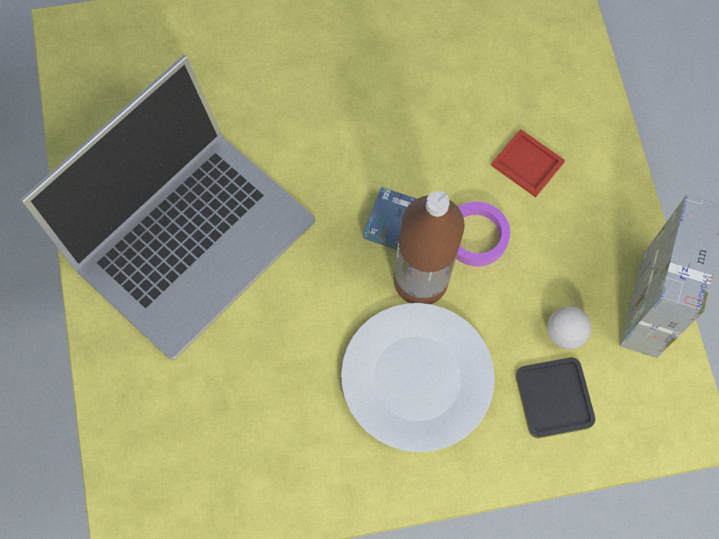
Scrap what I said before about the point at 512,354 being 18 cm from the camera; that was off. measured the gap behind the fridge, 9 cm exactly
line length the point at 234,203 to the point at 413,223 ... 39 cm
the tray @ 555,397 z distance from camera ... 172 cm
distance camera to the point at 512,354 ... 175 cm
